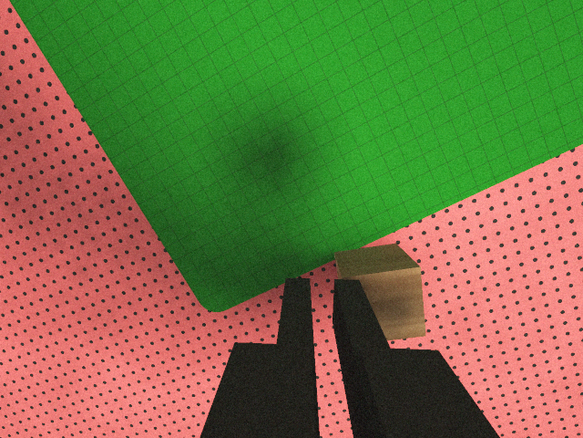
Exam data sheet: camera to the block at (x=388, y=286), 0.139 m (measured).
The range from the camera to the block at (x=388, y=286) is 0.139 m.
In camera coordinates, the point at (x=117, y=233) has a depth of 0.181 m.
